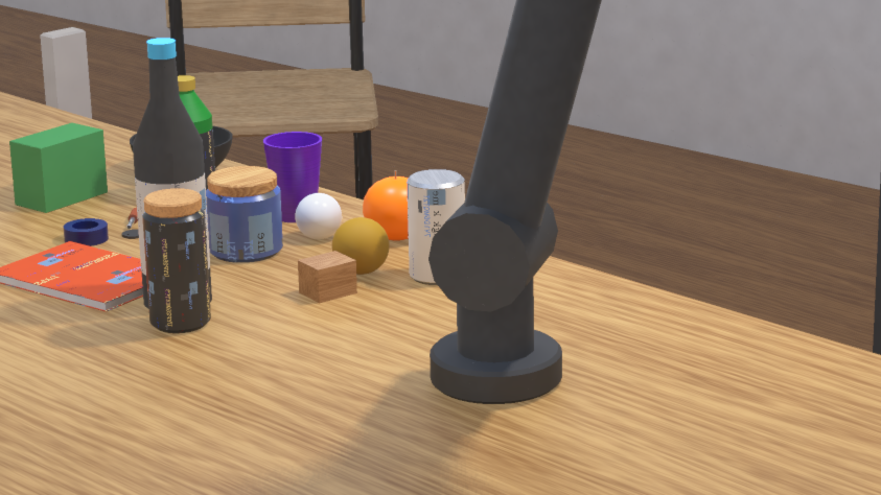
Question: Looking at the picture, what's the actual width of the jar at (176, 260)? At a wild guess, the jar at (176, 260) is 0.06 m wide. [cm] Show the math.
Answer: Depth ≈ 225.6 cm
Endpoints: (145, 263), (207, 258)
Apparent size = √((207 − 145)² + (263 − 258)²) = 62 px
Focal length ≈ 2100 px
Actual size = depth × apparent size ÷ focal length = 225.6 × 62 ÷ 2100 = 6.7 cm
